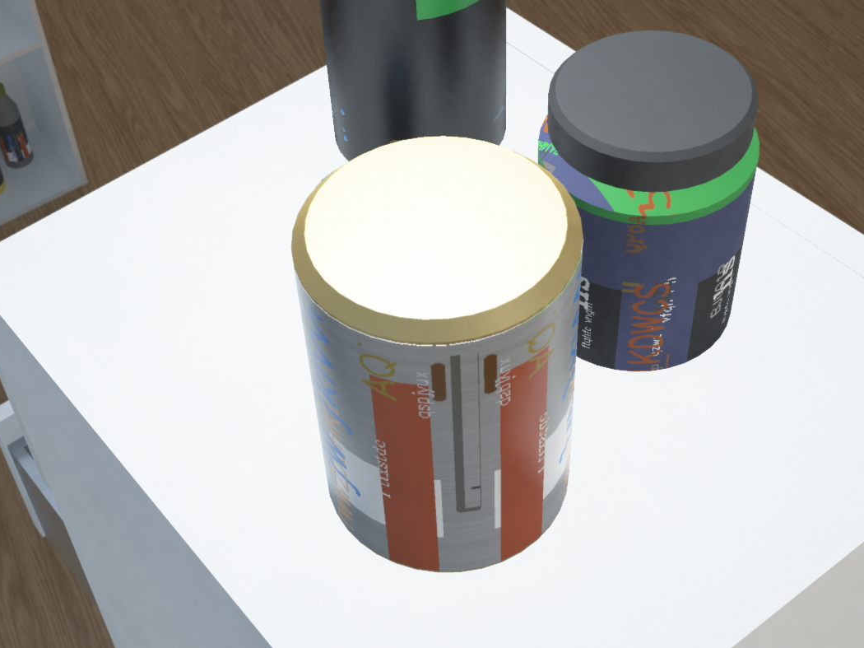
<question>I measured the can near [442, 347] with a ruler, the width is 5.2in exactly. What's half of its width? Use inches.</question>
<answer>2.6in</answer>
